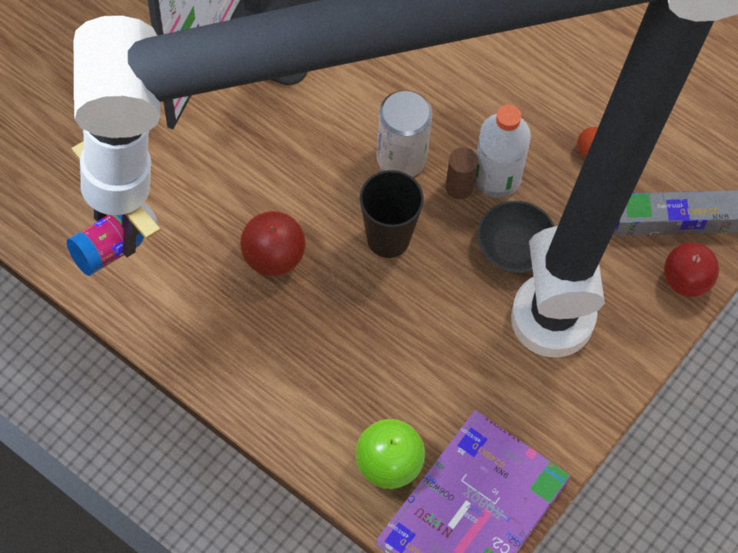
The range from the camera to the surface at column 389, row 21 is 5.2 feet.
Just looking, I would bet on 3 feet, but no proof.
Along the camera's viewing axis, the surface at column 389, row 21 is 5.2 feet out.
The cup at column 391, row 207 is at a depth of 7.4 feet.
